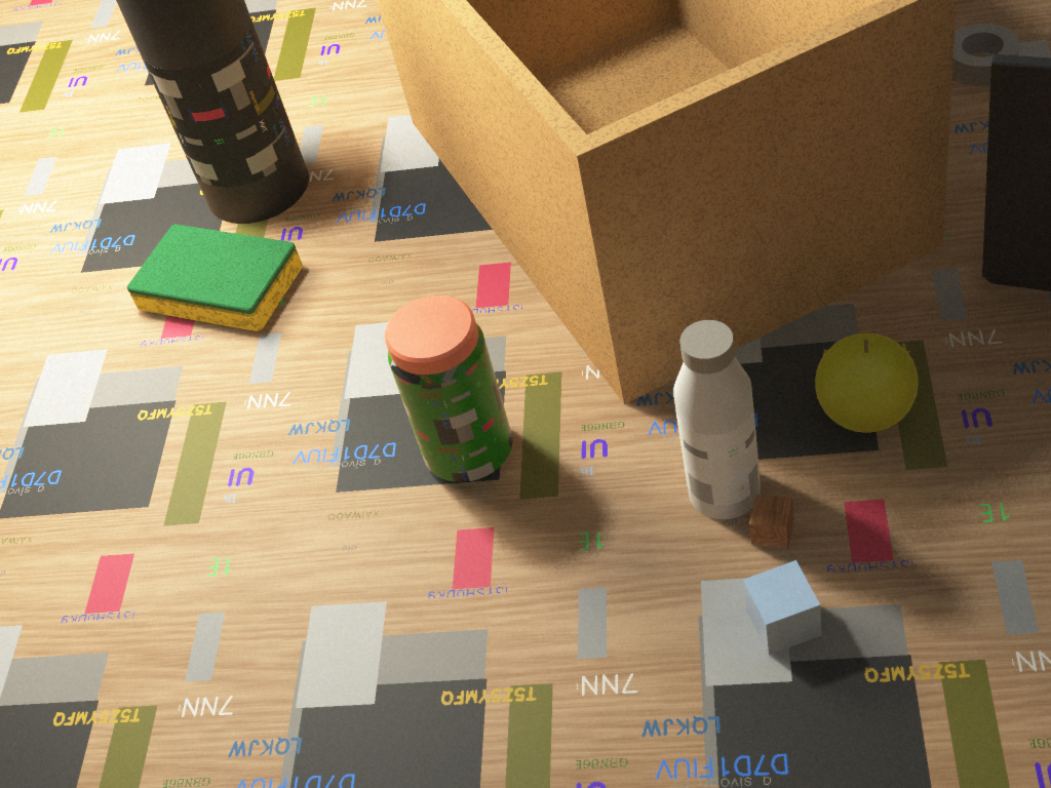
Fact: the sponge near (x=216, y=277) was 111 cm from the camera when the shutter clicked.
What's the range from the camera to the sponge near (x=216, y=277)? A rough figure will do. 111 cm
